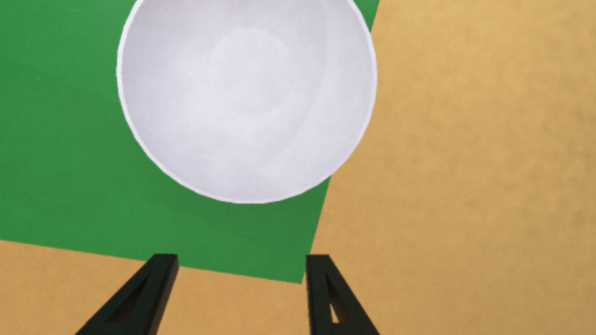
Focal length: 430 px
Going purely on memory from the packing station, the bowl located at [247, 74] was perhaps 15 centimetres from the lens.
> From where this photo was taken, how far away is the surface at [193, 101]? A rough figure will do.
36 centimetres
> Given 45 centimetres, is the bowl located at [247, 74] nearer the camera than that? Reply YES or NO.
YES
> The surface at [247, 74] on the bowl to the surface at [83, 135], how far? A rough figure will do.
16 centimetres
